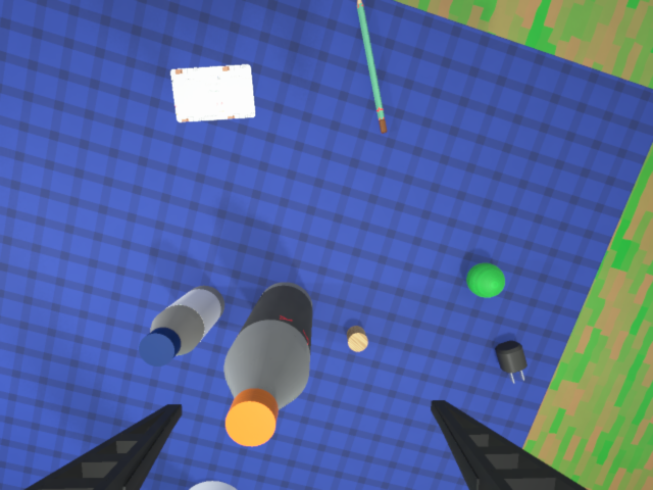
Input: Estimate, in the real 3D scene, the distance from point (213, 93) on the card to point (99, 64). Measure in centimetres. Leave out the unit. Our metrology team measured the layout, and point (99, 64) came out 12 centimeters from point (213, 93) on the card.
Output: 12
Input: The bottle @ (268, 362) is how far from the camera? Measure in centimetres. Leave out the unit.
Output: 21.4
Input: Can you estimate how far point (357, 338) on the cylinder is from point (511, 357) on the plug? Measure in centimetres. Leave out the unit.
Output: 18
